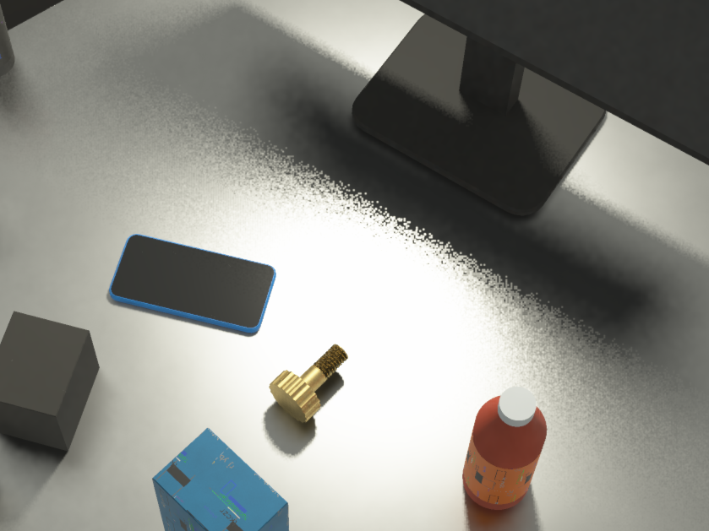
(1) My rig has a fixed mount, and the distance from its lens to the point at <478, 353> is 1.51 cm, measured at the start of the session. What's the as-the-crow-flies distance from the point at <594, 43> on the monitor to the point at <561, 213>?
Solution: 0.21m.
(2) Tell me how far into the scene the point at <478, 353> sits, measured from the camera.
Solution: About 1.51m, going by the photo. Is 1.51 cm a typo?
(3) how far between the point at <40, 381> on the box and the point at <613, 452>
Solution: 0.52m.
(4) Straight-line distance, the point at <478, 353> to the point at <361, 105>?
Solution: 0.29m.
